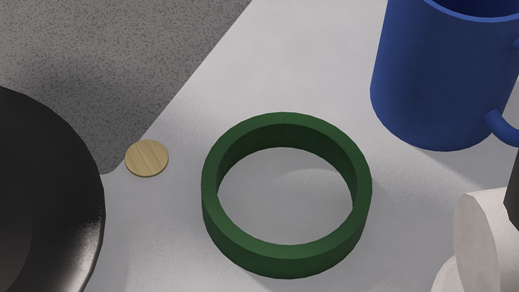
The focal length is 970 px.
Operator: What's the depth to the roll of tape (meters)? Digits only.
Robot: 0.549
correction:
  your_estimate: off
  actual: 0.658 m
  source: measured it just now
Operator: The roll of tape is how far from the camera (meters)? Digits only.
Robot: 0.658
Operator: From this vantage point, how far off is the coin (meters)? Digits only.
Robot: 0.658
